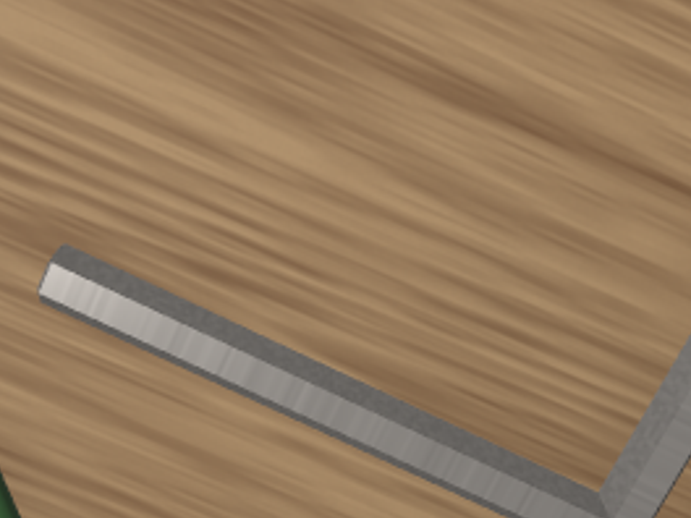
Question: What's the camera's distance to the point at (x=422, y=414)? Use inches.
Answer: 5.1

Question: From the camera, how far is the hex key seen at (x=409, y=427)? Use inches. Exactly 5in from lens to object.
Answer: 5

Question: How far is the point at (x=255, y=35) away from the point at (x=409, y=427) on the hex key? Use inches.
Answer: 2

